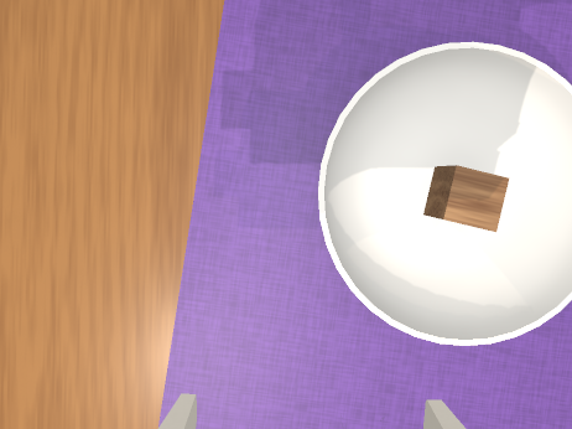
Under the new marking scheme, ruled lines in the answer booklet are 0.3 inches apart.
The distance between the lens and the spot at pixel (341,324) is 10.5 inches.
